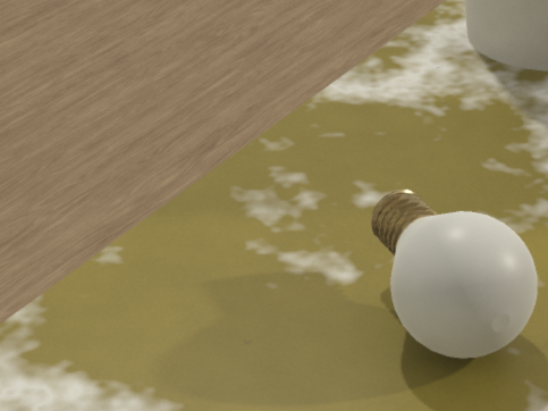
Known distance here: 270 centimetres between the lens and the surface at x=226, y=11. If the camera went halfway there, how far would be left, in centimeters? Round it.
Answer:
135
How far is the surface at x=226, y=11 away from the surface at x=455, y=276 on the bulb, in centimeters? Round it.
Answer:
236
